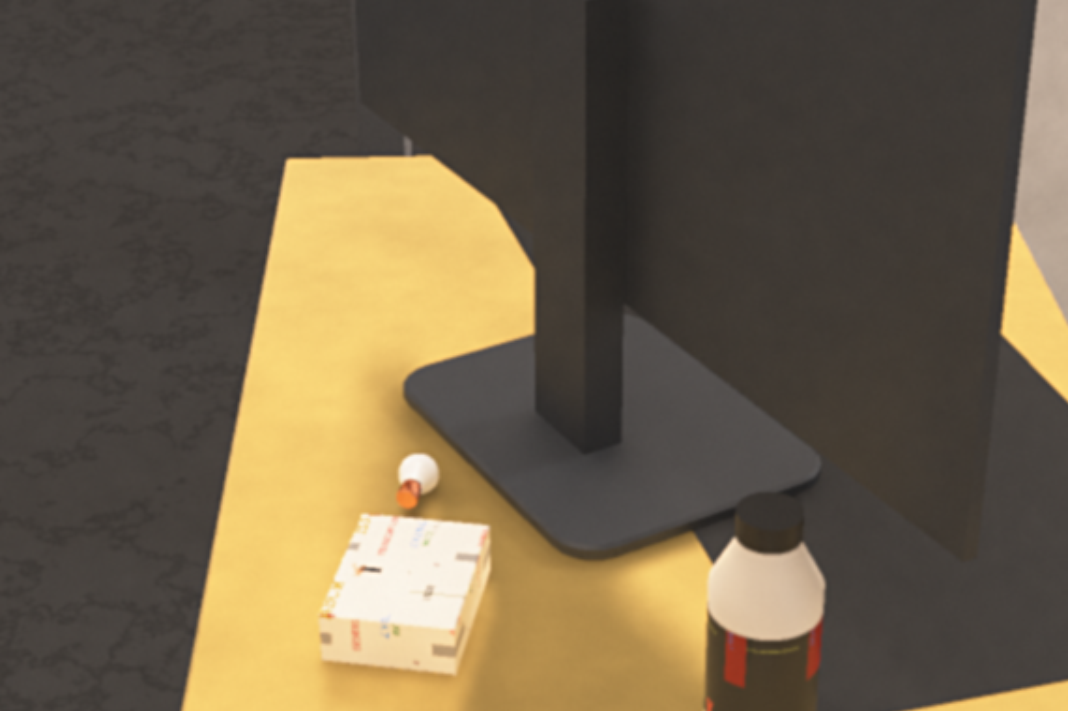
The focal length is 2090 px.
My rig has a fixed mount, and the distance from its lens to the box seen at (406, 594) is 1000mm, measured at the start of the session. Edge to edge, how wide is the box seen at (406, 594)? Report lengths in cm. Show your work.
Depth = 100.0 cm (from the question)
Endpoints: (333, 585), (478, 601)
Size in the image = √((478 - 333)² + (601 - 585)²) = 146 px
True size = depth · size in the image / focal length = 100.0 · 146 / 2090 = 7.0 cm
